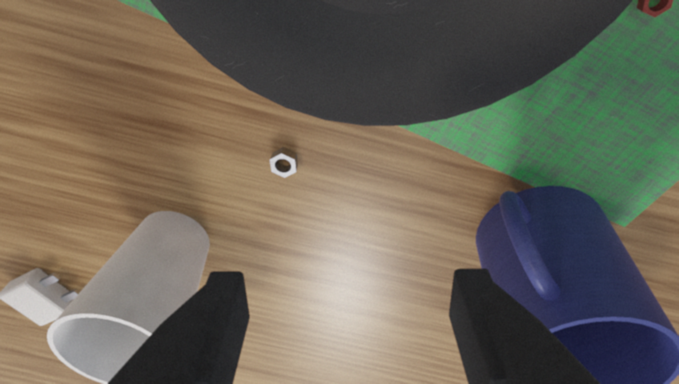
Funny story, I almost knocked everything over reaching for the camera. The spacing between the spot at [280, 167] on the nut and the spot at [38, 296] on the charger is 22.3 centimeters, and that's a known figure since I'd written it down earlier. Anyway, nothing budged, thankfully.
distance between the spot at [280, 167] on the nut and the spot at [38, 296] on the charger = 22.3 centimeters
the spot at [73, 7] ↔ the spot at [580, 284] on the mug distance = 27.6 centimeters
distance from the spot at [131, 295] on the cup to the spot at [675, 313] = 35.9 centimeters
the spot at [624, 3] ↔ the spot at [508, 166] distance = 10 centimeters
